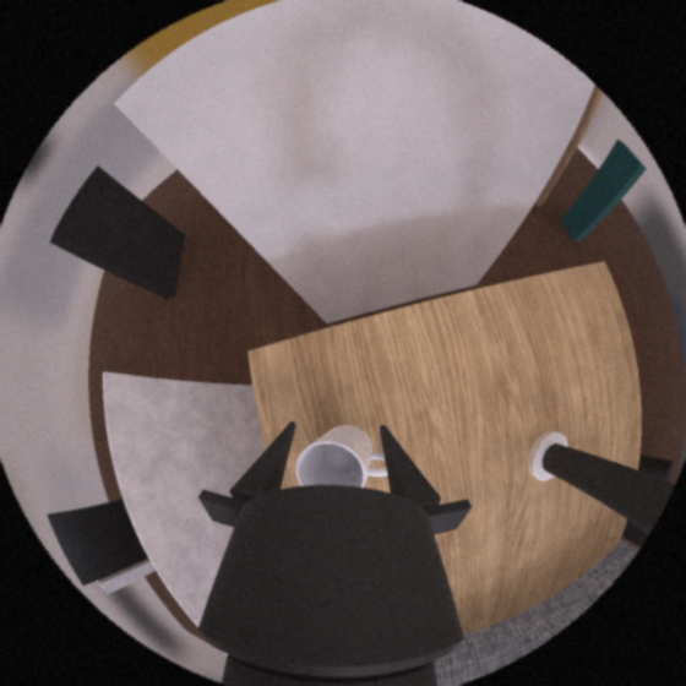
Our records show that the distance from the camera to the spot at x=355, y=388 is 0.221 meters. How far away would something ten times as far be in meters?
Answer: 2.21 meters.
